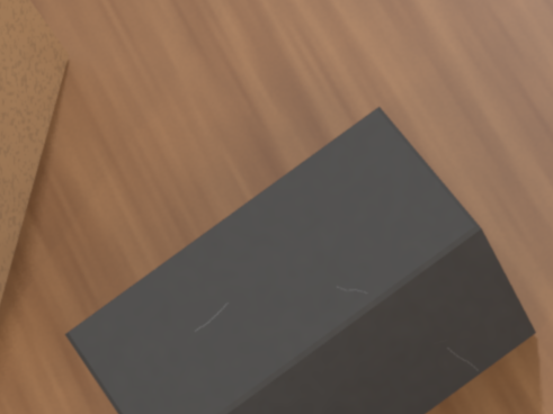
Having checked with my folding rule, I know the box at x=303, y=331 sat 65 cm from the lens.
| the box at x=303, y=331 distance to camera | 65 cm |
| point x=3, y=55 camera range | 76.1 cm |
